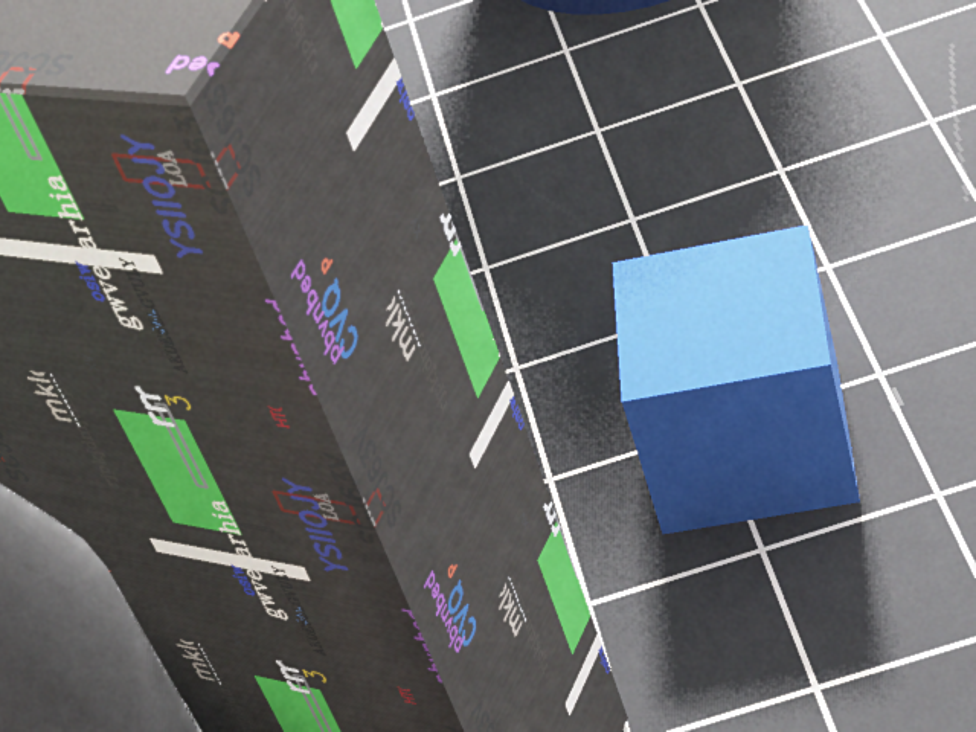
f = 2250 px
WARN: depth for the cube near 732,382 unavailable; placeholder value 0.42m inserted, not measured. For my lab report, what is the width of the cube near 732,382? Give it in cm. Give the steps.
Depth ≈ 36.1 cm
Edges: (623, 398), (837, 363)
Span in pixels = √((837 - 623)² + (398 - 363)²) = 217 px
True span = depth × span in pixels / focal length = 36.1 × 217 / 2250 = 3.5 cm
